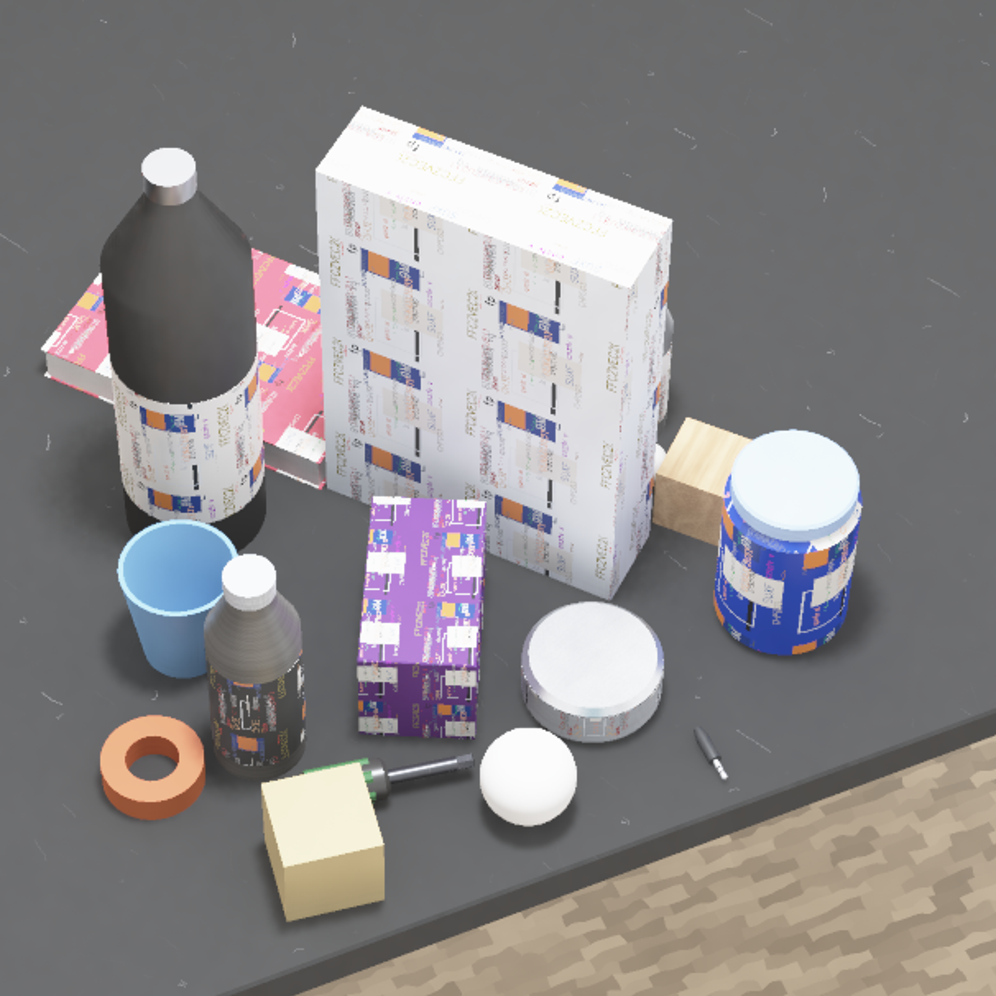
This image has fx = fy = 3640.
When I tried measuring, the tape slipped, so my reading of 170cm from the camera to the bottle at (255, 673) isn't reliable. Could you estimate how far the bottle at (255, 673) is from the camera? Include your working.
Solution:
Actual size ~ 5.3 cm
Endpoints: (208, 670), (301, 664)
Size in pixels = sqrt((301 - 208)**2 + (670 - 664)**2) = 93 px
Depth = focal length * actual size / size in pixels = 3640 * 5.3 / 93 = 207.4 cm
